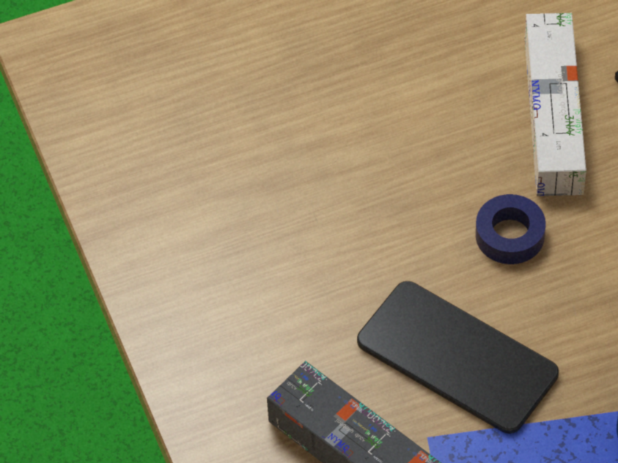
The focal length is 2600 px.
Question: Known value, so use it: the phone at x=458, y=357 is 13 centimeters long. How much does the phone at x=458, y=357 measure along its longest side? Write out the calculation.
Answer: Actual size ≈ 13.0 cm, as given
So the length is 13.0 cm.
